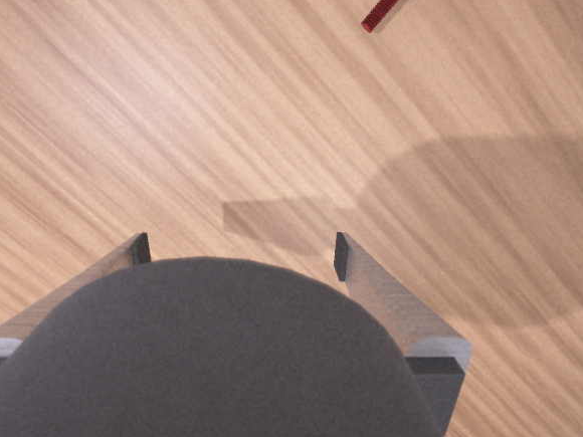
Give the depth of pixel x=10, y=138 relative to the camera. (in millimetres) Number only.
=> 176
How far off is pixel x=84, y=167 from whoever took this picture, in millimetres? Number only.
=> 180
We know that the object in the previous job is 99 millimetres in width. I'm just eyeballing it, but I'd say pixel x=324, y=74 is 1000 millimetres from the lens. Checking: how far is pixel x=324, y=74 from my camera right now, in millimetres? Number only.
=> 160
